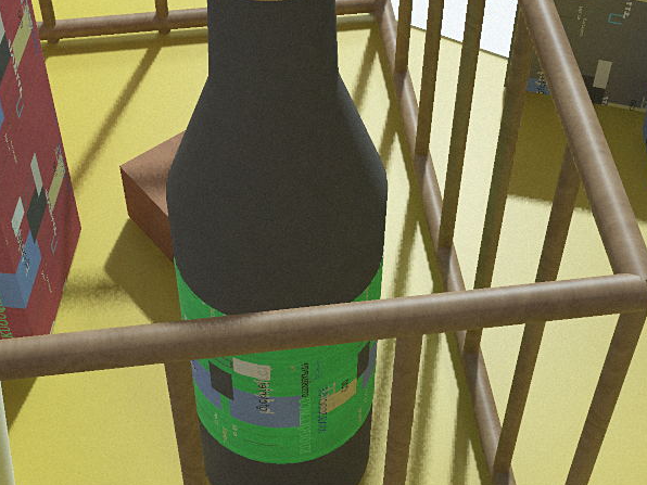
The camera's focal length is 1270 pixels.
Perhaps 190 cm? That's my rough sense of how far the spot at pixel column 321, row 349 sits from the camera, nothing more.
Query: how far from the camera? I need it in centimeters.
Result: Roughly 35.7 cm from the viewpoint.
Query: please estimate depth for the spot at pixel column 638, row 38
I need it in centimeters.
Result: Looks like 52.8 cm.
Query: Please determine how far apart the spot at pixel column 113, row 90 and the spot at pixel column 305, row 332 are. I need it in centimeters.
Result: That's roughly 32.5 cm.
